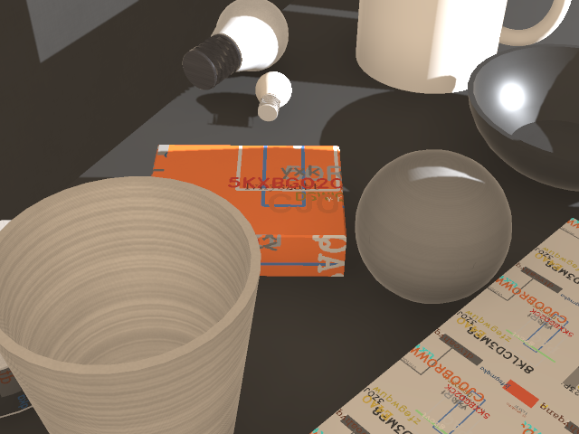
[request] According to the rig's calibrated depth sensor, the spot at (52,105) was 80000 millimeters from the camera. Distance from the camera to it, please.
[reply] It looks closer to 877 millimeters, so I'd double-check that 80000 millimeters.
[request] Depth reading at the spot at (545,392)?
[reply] Roughly 279 millimeters.
